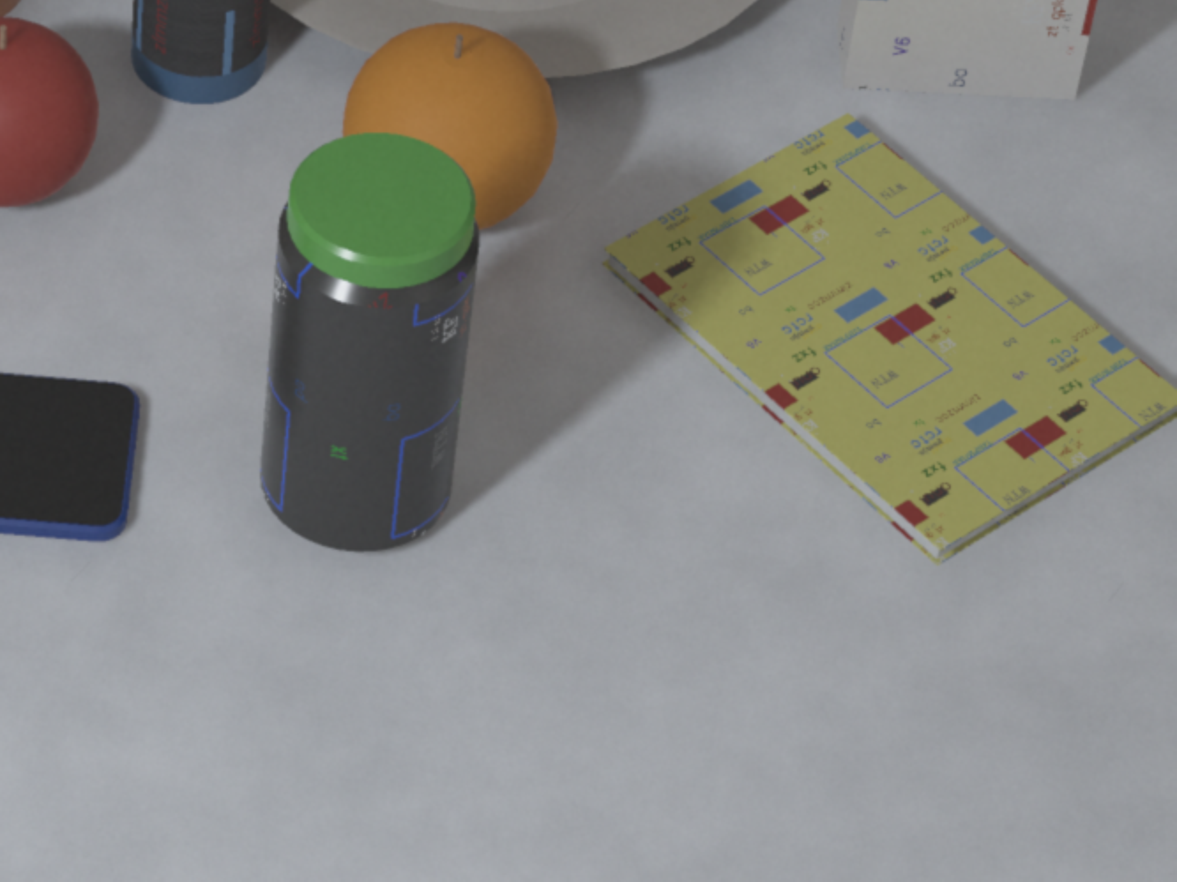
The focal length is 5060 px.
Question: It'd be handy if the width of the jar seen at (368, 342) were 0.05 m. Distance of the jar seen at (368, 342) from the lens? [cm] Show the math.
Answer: Physical size ≈ 6.9 cm
Opposite edges: (271, 333), (466, 350)
Apparent size = √((466 − 271)² + (350 − 333)²) = 196 px
Depth = focal length × physical size / apparent size = 5060 × 6.9 / 196 = 178.1 cm
